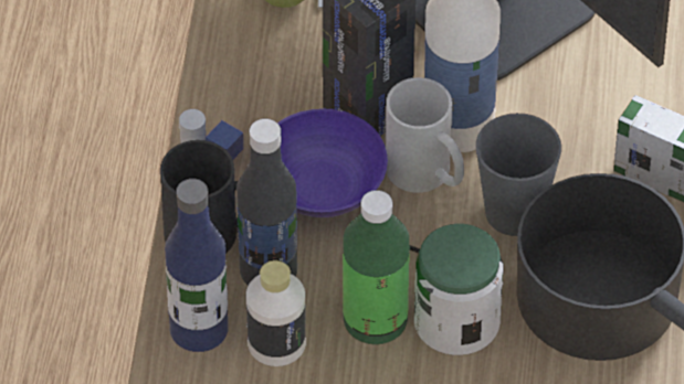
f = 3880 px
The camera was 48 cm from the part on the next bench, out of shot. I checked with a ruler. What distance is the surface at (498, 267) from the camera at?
387 cm
